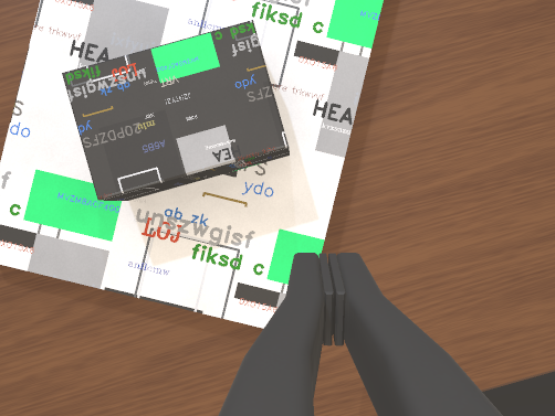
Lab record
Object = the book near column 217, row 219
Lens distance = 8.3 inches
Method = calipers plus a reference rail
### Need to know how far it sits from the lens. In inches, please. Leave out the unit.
8.3

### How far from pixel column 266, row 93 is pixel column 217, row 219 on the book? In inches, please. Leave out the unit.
2.6

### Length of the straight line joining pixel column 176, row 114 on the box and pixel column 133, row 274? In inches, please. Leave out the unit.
3.3

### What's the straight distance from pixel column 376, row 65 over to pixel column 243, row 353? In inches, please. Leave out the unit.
6.5

